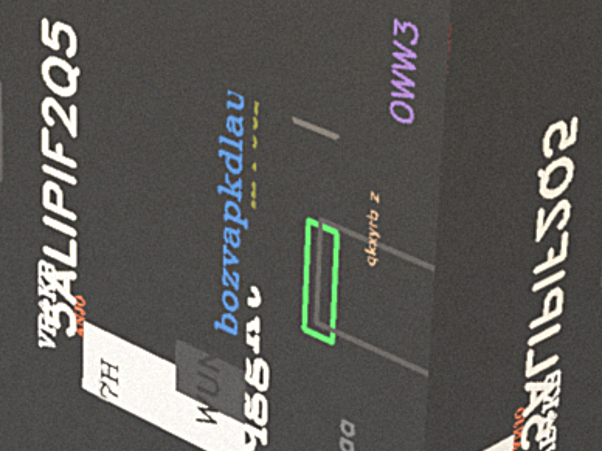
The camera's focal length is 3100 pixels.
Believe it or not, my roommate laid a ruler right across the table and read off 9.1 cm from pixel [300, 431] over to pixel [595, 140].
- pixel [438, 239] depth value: 63.6 cm
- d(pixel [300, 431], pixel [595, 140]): 9.1 cm
